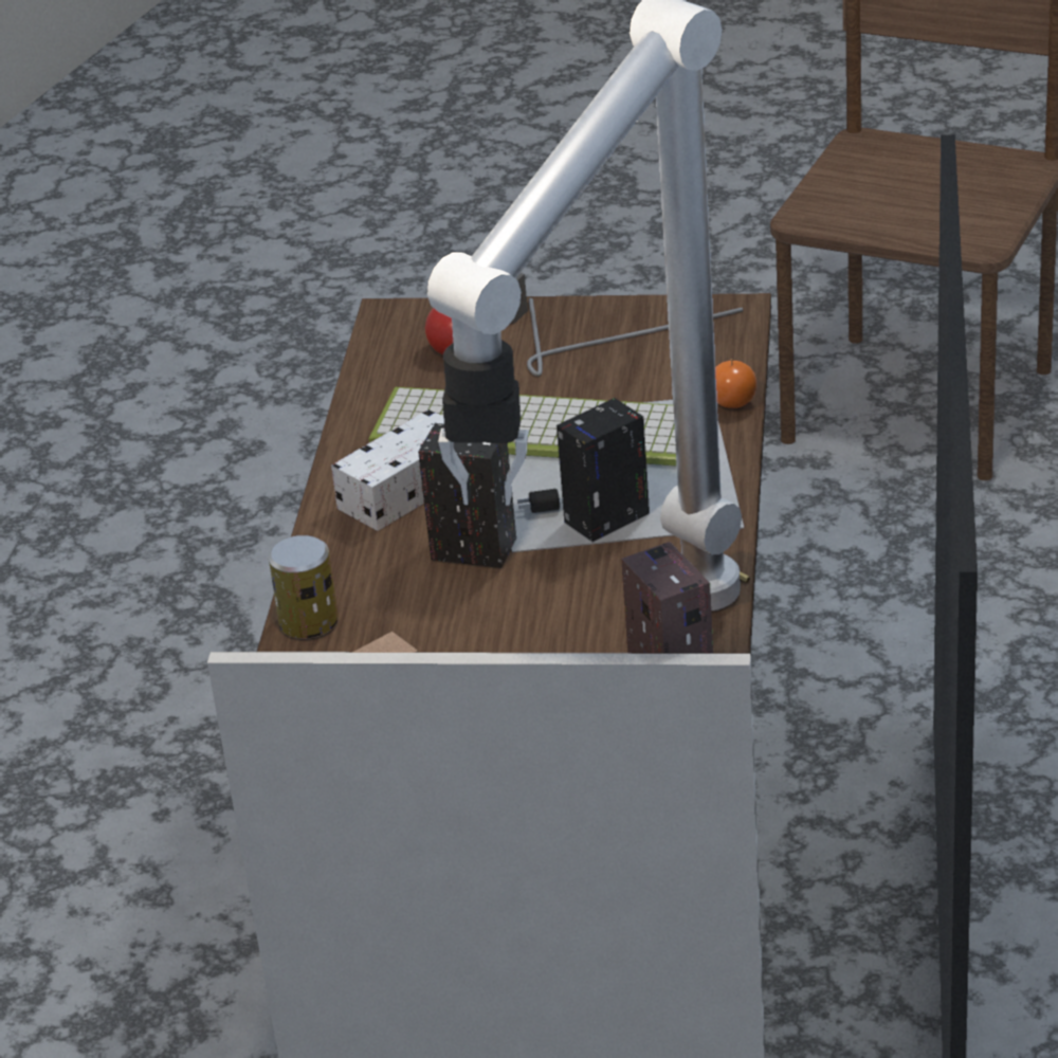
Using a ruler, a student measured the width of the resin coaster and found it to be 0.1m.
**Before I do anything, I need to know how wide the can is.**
About 0.07m

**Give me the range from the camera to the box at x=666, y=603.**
About 3.08m

